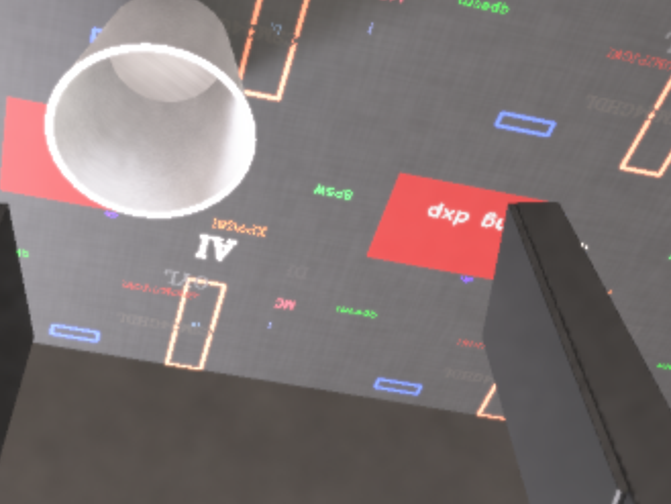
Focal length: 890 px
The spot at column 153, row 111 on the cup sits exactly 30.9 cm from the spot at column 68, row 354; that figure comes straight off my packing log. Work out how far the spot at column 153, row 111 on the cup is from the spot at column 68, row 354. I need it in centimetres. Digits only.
30.9
